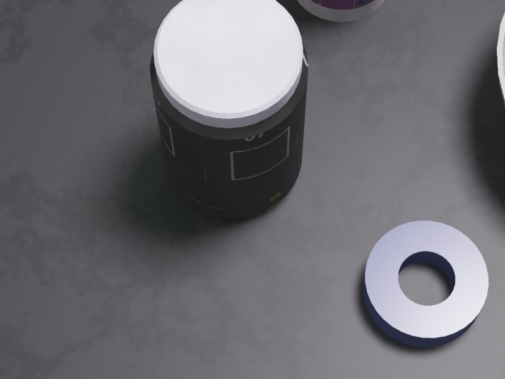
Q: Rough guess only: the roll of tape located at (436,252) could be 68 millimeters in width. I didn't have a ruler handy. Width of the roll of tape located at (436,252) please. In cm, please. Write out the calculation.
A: Distance from the camera ~ 74.1 cm
Edges: (366, 262), (483, 304)
Apparent size = sqrt((483 - 366)**2 + (304 - 262)**2) = 124 px
Focal length ~ 1330 px
True size = distance from the camera * apparent size / focal length = 74.1 * 124 / 1330 = 6.9 cm
